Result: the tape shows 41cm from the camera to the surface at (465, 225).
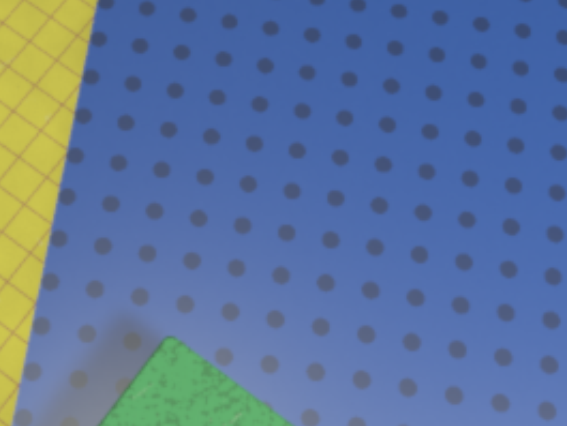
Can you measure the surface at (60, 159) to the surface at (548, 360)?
21.9cm
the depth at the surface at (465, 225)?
41cm
